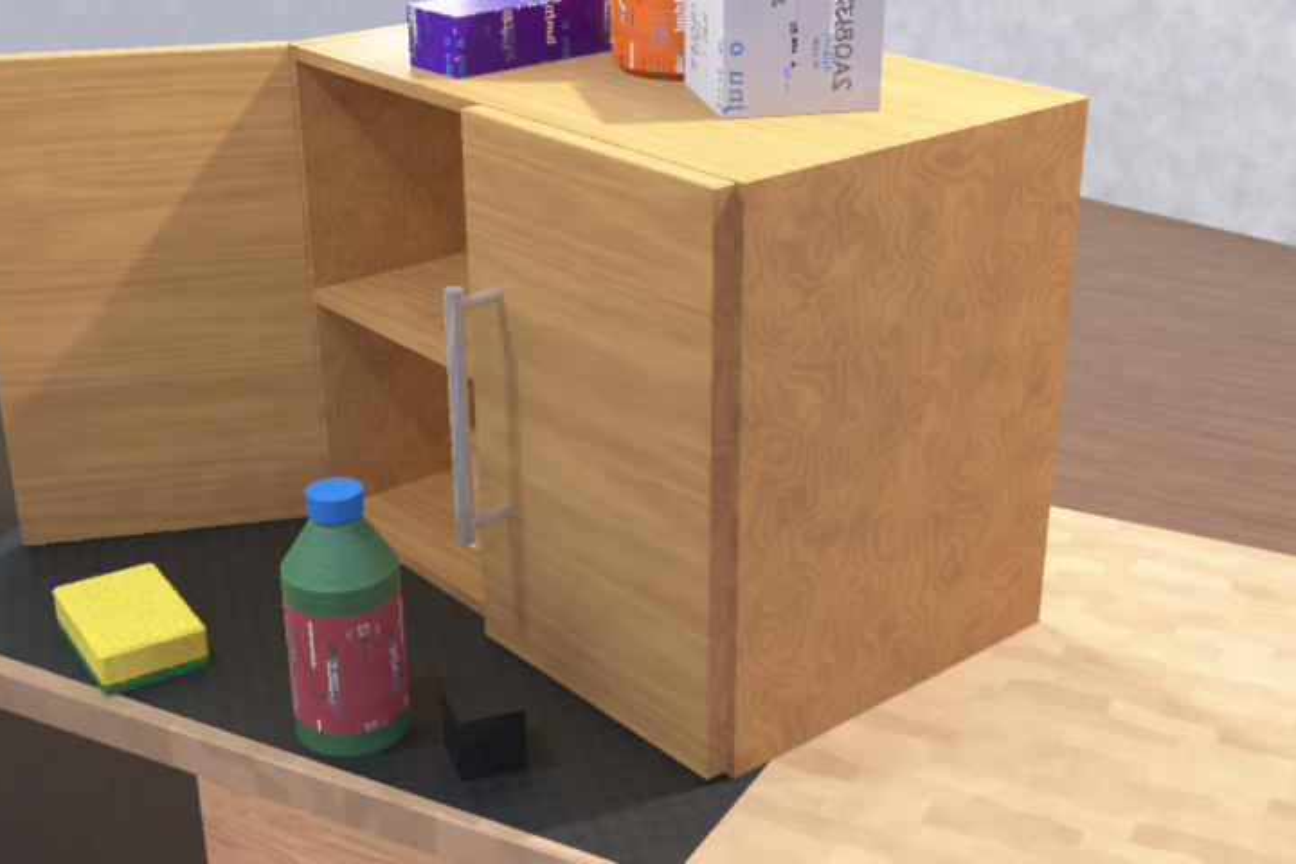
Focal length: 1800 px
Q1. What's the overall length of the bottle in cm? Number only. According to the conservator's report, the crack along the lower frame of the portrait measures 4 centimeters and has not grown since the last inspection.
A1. 15.5

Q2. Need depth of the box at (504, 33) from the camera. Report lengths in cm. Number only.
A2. 104.5

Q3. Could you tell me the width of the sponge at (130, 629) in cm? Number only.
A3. 7.2

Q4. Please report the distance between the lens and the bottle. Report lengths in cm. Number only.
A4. 95.4

